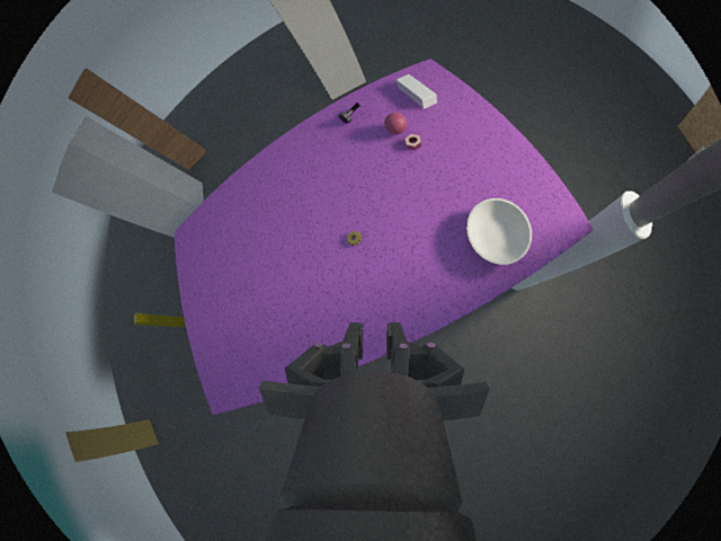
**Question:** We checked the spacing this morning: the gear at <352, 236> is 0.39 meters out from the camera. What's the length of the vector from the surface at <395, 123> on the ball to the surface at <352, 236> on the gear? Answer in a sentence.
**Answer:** The vector from the surface at <395, 123> on the ball to the surface at <352, 236> on the gear has a length of 0.214 meters.

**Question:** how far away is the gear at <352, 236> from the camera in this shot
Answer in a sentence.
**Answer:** The distance between the lens and the gear at <352, 236> is 0.39 meters.

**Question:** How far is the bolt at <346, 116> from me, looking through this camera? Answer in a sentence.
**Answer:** The z-distance from the camera to the bolt at <346, 116> is 0.424 meters.

